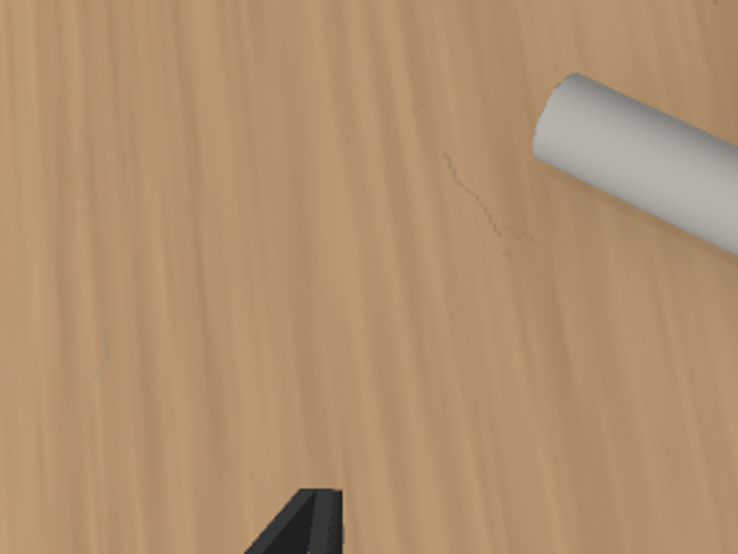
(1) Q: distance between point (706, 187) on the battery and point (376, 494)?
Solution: 6.7 cm.
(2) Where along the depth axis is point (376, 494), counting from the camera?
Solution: 22.6 cm.
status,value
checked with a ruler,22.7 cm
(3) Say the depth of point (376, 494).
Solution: 22.7 cm.
